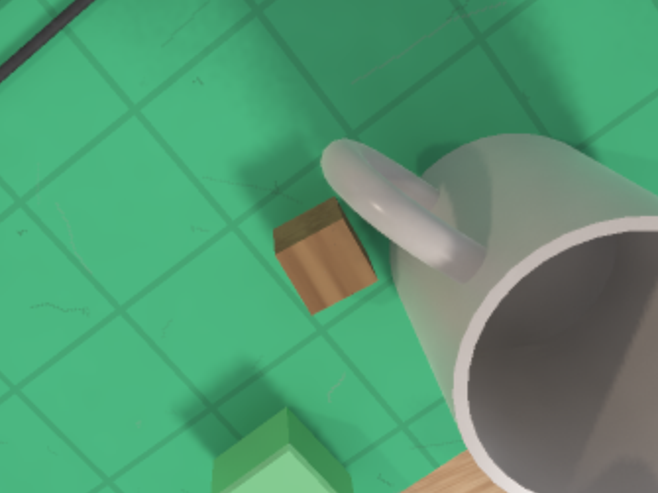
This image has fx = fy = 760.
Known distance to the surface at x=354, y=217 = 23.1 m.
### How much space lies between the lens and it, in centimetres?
That 23.1 m doesn't fit this picture. I'd estimate 23.1 centimetres.

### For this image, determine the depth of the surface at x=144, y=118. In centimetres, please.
21.4 centimetres

